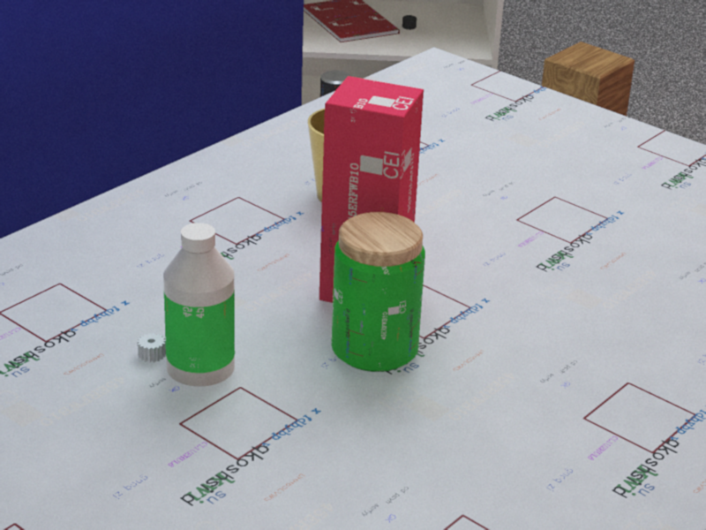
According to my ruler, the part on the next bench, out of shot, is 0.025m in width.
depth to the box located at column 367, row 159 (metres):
1.36
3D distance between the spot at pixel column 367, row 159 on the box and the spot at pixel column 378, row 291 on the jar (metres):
0.14
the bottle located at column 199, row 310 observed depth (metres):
1.28
